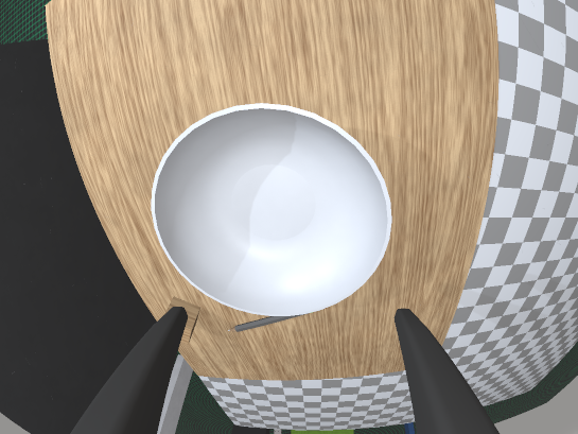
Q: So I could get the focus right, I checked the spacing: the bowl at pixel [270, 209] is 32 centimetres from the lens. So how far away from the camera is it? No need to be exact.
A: 32 centimetres
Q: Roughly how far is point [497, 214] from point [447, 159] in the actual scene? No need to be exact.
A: 13 centimetres
